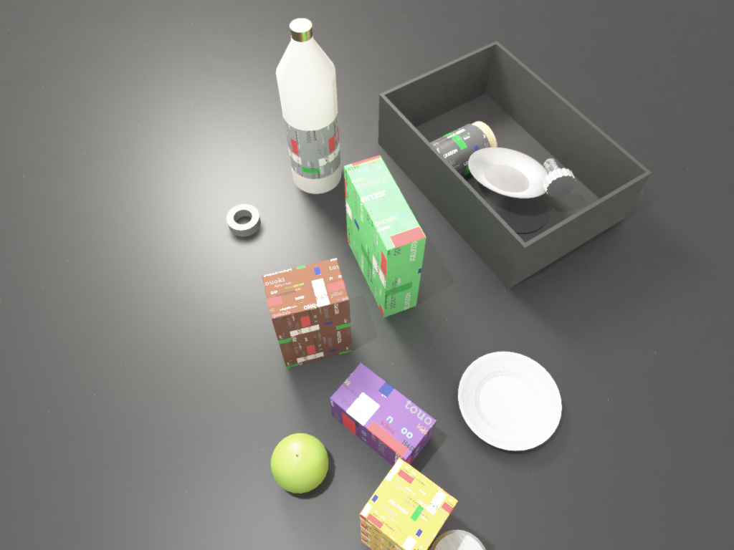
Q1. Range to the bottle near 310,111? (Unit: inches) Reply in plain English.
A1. The bottle near 310,111 is at a depth of 35.3 in.

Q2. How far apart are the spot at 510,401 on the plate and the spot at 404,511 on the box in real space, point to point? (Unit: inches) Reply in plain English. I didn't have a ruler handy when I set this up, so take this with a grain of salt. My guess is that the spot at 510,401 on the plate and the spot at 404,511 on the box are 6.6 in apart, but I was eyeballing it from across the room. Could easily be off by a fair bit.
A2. A string stretched from the spot at 510,401 on the plate to the spot at 404,511 on the box would measure 12.5 in.

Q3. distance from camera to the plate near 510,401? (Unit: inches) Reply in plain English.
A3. The z-distance from the camera to the plate near 510,401 is 33.7 in.

